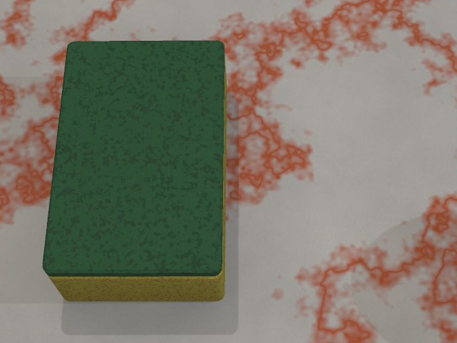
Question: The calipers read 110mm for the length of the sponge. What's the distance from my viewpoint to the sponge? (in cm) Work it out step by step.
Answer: Actual size = 11.0 cm (from the question)
Edges: (133, 301), (136, 41)
Size in pixels = √((136 - 133)² + (301 - 41)²) = 260 px
Focal length ≈ 830 px
Depth = focal length × actual size / size in pixels = 830 × 11.0 / 260 = 35.1 cm
